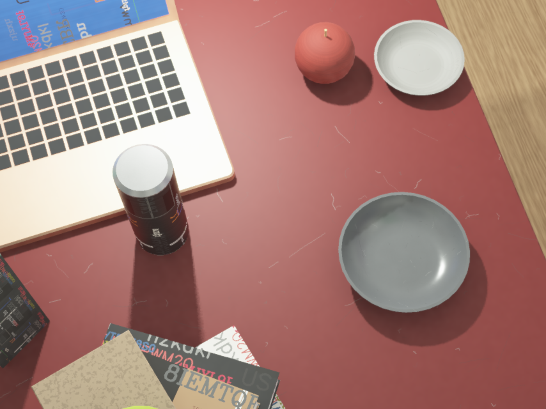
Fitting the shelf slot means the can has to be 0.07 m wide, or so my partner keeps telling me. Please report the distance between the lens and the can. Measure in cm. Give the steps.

True size ≈ 5.0 cm
Edge pixels: (124, 206), (179, 192)
Size in pixels = sqrt((179 - 124)^2 + (206 - 192)^2) = 57 px
Focal length ≈ 930 px
Depth = focal length * true size / size in pixels = 930 * 5.0 / 57 = 81.6 cm
